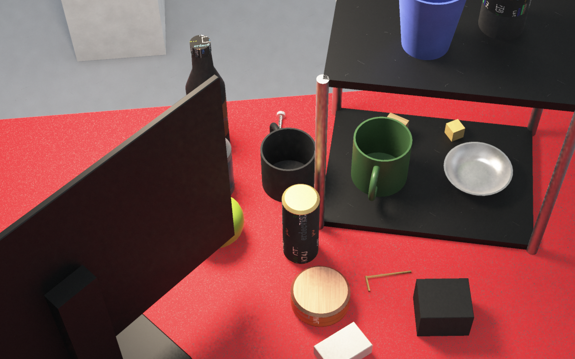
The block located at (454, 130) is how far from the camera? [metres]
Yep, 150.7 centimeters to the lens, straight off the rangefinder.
1.507 m.

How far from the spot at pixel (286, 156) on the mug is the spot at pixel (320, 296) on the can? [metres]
0.275 m

